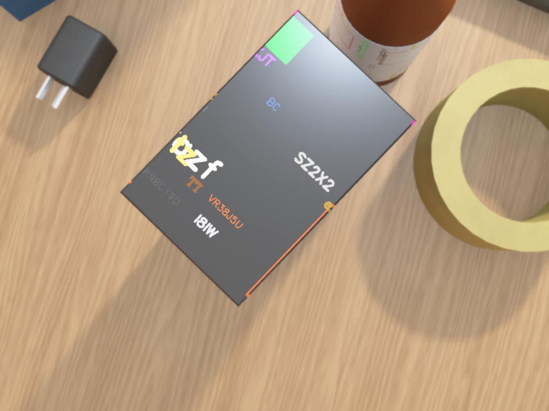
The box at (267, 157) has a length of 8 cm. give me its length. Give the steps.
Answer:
Actual span ≈ 8.0 cm (your figure)
So the length is 8.0 cm.
